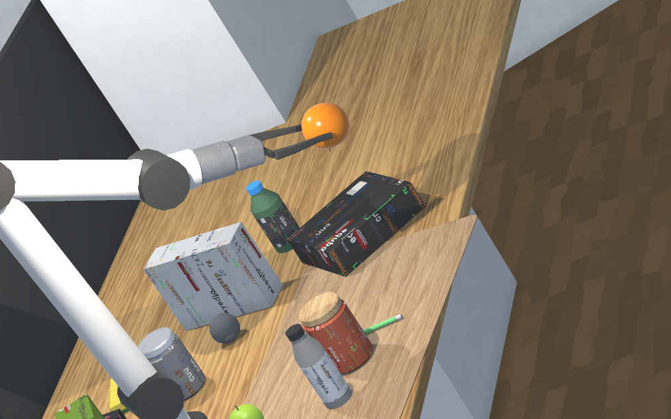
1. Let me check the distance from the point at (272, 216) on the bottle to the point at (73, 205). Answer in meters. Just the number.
0.6
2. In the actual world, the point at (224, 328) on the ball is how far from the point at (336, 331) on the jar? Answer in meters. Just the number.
0.4
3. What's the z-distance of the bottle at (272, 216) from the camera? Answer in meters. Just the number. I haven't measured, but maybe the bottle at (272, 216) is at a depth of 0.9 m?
4.6
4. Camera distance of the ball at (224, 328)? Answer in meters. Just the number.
4.4
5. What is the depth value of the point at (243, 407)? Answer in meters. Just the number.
4.1
